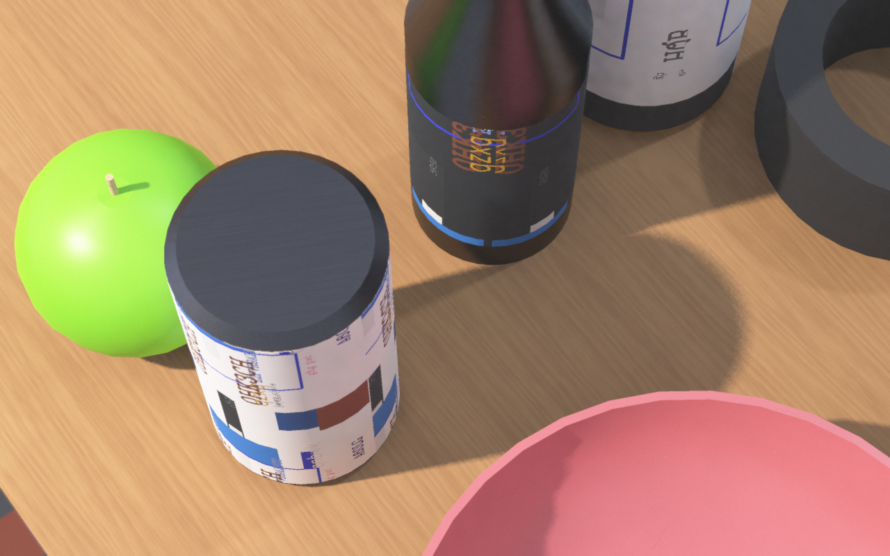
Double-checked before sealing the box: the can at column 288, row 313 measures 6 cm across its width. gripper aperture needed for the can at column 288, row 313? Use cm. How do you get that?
Physical size = 6.0 cm (as stated)
Answer: 6.0 cm
